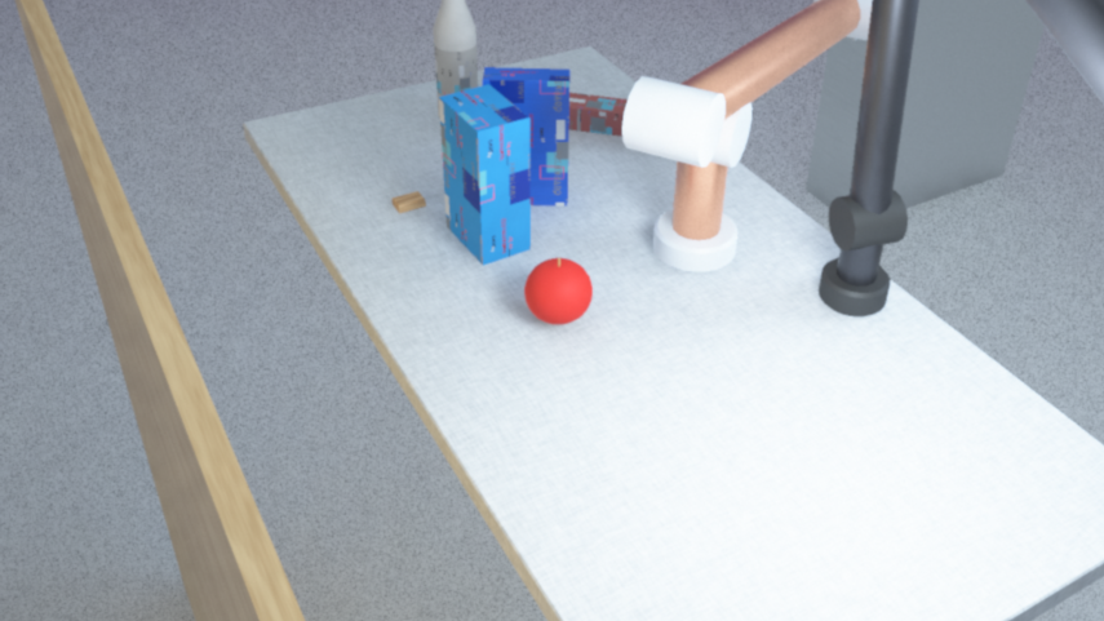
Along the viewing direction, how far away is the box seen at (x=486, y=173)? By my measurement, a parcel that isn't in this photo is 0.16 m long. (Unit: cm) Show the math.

Actual size ≈ 20.8 cm
Edge pixels: (482, 87), (492, 261)
Size in the image = √((492 − 482)² + (261 − 87)²) = 174 px
Focal length ≈ 1100 px
Depth = focal length × actual size / size in the image = 1100 × 20.8 / 174 = 131.5 cm
